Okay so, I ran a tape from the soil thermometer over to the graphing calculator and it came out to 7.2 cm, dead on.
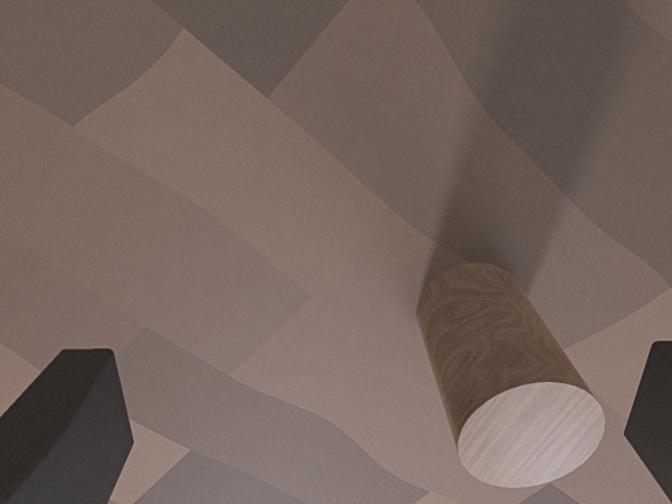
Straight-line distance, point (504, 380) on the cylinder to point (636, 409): 3.2 cm.
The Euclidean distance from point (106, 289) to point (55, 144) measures 4.8 cm.
